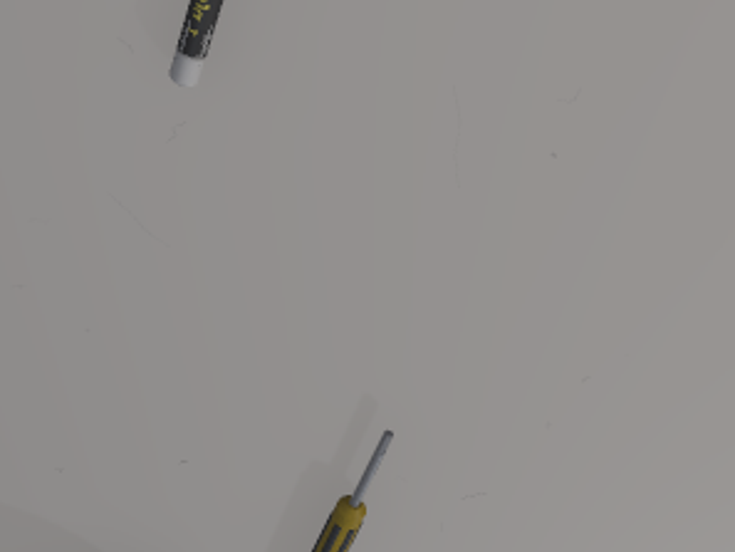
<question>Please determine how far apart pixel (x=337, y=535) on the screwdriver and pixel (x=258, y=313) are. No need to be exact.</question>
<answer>12 cm</answer>
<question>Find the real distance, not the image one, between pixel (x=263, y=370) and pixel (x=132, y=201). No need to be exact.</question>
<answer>9 cm</answer>
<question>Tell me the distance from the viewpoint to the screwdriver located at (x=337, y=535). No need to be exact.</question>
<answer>51 cm</answer>
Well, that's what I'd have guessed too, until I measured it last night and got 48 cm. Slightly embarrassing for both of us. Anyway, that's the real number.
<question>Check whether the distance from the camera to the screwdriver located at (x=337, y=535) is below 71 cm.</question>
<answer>Yes</answer>
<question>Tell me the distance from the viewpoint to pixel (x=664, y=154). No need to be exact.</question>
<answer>38 cm</answer>
